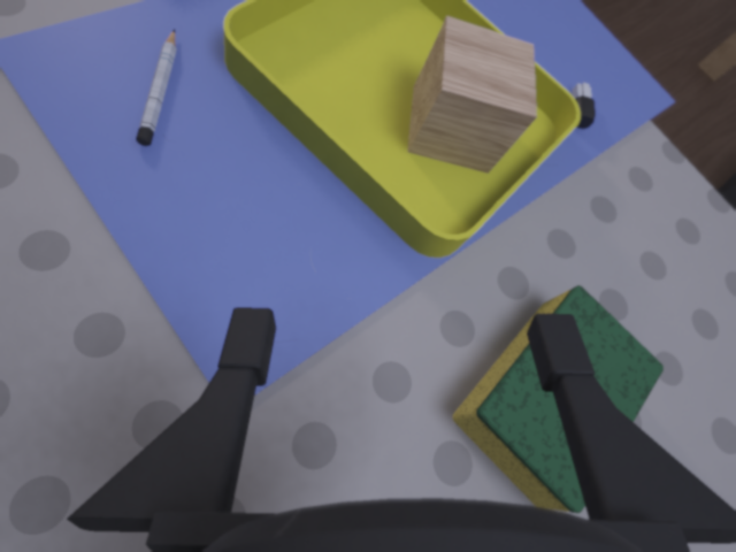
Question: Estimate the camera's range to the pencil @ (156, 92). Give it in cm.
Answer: The depth is 26.2 cm.

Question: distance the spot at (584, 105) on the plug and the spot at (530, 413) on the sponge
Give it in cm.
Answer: Approximately 23.8 cm.

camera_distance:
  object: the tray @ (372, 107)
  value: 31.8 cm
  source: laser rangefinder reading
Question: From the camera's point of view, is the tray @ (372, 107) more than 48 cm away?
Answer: no

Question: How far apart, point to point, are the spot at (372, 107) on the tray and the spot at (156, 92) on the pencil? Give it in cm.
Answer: I get 13.5 cm.

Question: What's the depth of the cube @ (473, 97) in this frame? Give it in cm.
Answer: The depth is 26.2 cm.

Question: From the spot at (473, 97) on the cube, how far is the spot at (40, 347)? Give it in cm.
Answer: I get 25.6 cm.

